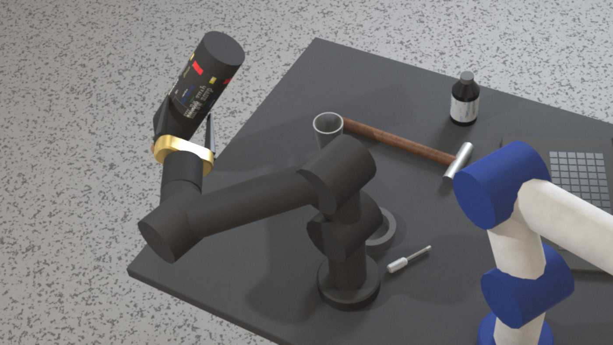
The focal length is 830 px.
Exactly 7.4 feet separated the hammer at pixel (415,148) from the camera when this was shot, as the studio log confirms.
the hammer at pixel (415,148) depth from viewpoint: 7.4 feet
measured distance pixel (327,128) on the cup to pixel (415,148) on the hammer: 0.8 feet
